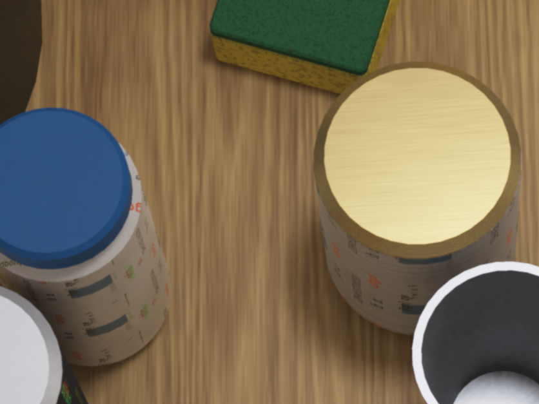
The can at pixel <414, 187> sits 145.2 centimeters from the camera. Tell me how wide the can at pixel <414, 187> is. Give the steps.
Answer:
Distance from the camera: about 145.2 cm (as stated)
Edges: (320, 211), (520, 183)
Size in the image = sqrt((520 - 320)^2 + (211 - 183)^2) = 202 px
Focal length: about 2950 px
Actual size = distance from the camera * size in the image / focal length = 145.2 * 202 / 2950 = 9.9 cm
